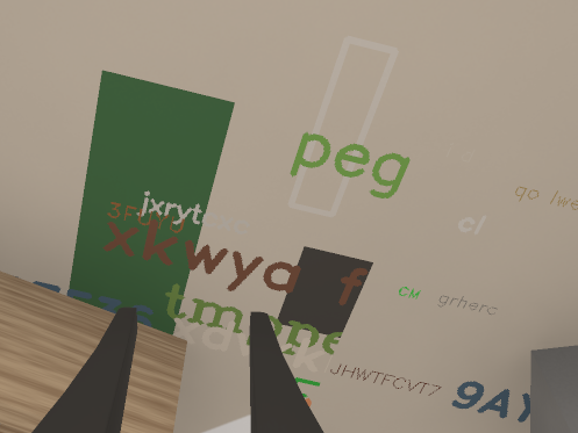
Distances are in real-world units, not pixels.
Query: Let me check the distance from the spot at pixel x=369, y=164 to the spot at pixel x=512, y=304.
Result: approx. 2.5 inches
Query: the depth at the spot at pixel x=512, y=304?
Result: approx. 8 inches
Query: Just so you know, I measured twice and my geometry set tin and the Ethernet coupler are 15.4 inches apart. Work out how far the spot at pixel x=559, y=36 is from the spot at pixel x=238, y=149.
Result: approx. 3.2 inches
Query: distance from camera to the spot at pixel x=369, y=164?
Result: approx. 7 inches
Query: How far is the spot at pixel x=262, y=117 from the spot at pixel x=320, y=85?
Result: approx. 0.7 inches
